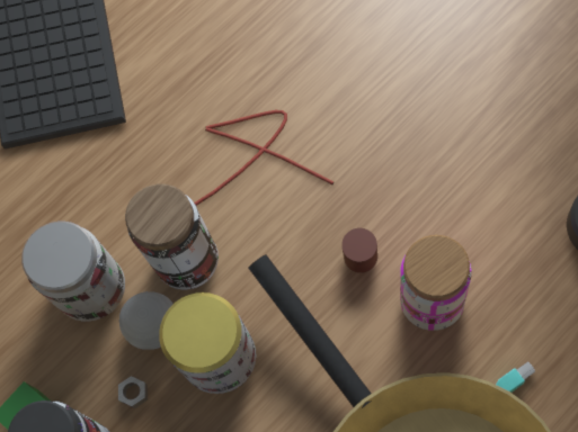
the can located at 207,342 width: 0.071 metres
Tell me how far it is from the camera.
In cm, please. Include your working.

Real span = 7.1 cm (your figure)
Edge pixels: (180, 371), (237, 314)
Apparent span = sqrt((237 - 180)^2 + (371 - 314)^2) = 81 px
Focal length ≈ 1050 px
Distance = focal length * real span / apparent span = 1050 * 7.1 / 81 = 92.0 cm
